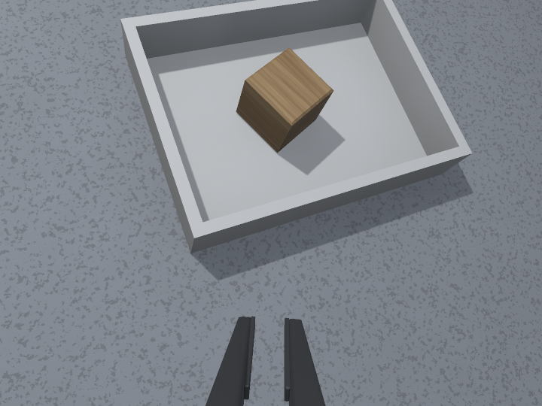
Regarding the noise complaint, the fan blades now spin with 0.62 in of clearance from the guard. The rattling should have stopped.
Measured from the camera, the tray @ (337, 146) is 10.2 in away.
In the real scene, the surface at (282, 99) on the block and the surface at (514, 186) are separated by 6.5 in, point to point.
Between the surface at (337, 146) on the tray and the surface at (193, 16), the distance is 4.2 in.
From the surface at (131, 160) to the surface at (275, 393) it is 5.4 in.
